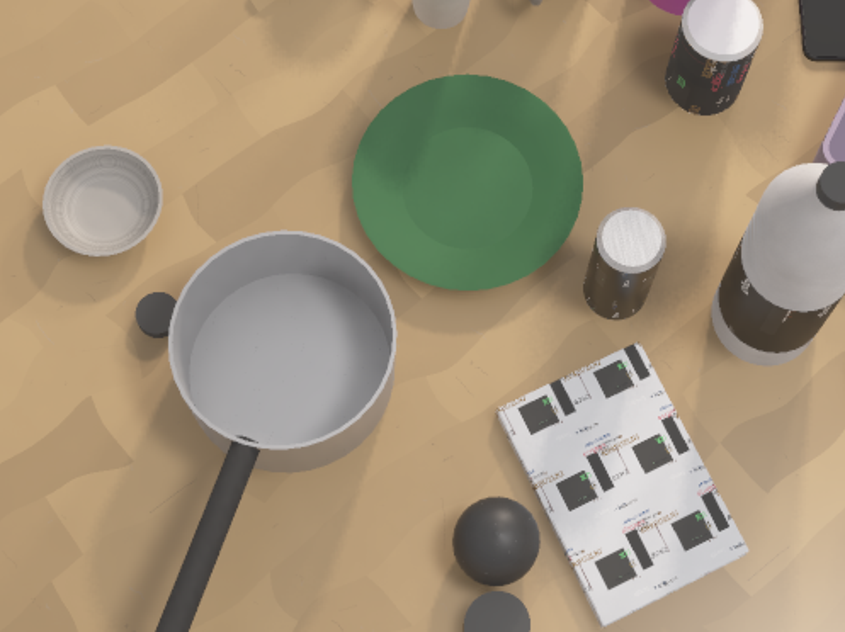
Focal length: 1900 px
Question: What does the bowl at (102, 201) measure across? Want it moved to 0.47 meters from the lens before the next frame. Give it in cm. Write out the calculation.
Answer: Distance from the camera ≈ 153.7 cm
Edge pixels: (43, 201), (162, 201)
Apparent size = 162 - 43 = 119 px
Real size = distance from the camera × apparent size / focal length = 153.7 × 119 / 1900 = 9.6 cm
